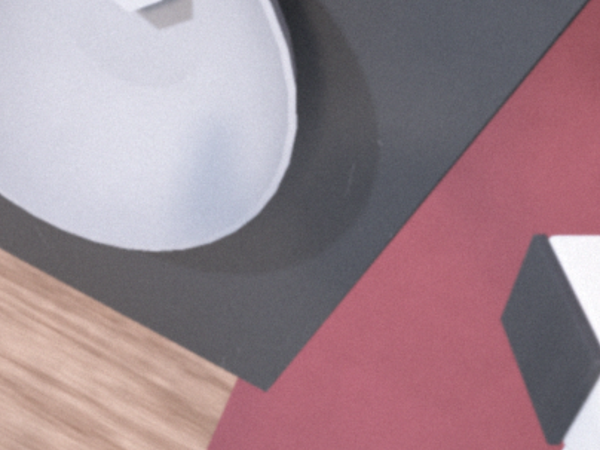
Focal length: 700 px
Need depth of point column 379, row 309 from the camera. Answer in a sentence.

Measured from the camera, point column 379, row 309 is 146.4 cm away.

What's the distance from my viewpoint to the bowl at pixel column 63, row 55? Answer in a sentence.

Measured from the camera, the bowl at pixel column 63, row 55 is 34 cm away.

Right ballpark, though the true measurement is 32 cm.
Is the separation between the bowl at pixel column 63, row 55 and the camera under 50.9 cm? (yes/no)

Yes.

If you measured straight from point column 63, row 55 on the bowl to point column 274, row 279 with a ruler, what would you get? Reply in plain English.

Straight-line distance, point column 63, row 55 on the bowl to point column 274, row 279: 16.3 cm.

